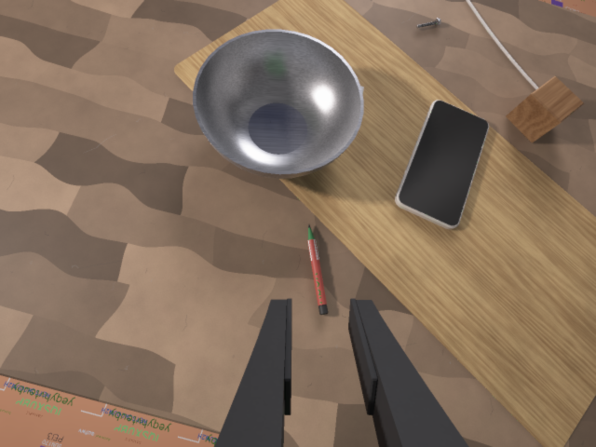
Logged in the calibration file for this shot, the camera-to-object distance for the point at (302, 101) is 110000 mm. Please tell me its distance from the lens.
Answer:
It looks closer to 392 mm, so I'd double-check that 110000 mm.
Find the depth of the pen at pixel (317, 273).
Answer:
About 333 mm.
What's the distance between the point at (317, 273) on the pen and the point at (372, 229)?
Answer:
About 78 mm.
